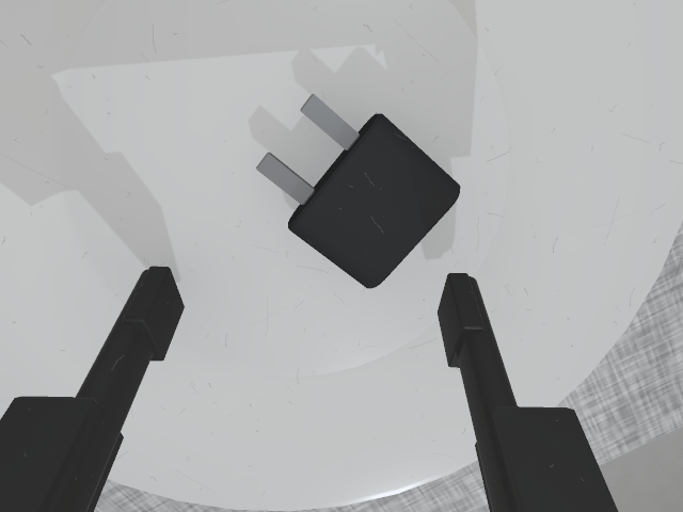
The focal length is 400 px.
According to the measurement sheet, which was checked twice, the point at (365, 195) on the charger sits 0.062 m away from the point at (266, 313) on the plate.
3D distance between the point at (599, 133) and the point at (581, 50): 0.027 m
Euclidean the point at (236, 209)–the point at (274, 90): 0.041 m
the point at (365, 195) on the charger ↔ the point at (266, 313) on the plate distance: 0.062 m
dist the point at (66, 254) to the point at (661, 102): 0.2 m
